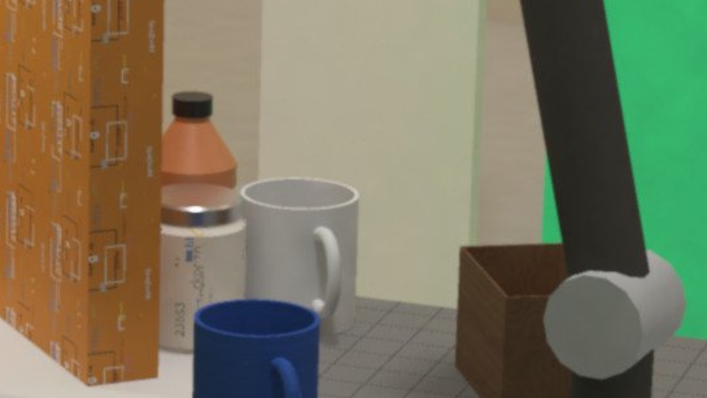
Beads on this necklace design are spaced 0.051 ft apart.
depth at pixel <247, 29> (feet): 20.5
